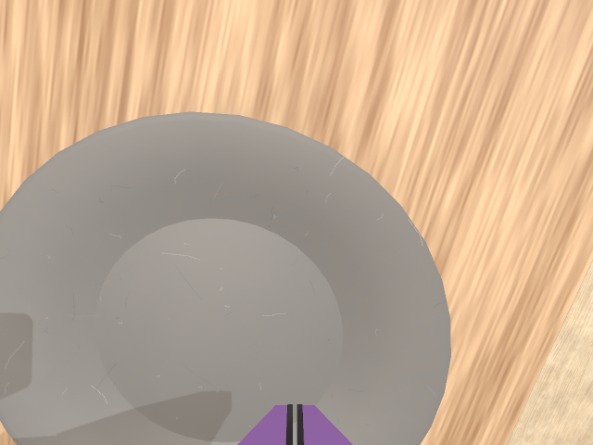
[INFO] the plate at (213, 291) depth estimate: 0.177 meters.
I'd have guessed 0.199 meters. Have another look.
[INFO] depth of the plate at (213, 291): 0.177 meters.
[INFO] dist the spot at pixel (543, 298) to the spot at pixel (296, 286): 0.114 meters.
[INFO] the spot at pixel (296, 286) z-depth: 0.176 meters.
